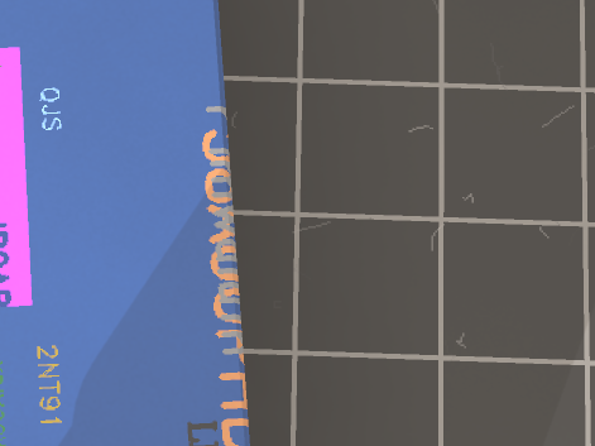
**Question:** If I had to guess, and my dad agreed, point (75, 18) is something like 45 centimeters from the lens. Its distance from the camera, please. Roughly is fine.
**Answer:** 42 centimeters

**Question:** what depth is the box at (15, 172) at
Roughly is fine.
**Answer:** 41 centimeters

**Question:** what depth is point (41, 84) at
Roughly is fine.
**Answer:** 42 centimeters

